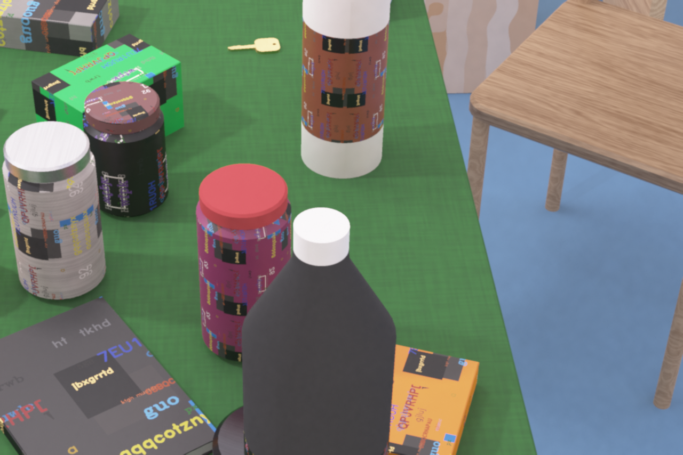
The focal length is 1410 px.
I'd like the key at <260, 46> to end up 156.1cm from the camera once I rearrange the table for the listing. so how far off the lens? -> 146.9cm
